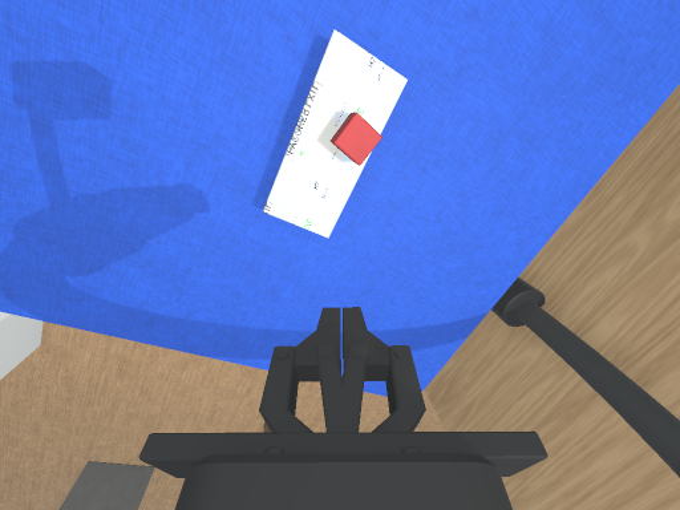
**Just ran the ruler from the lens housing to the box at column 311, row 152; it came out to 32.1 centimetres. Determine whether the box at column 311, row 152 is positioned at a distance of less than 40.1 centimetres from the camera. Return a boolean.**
true

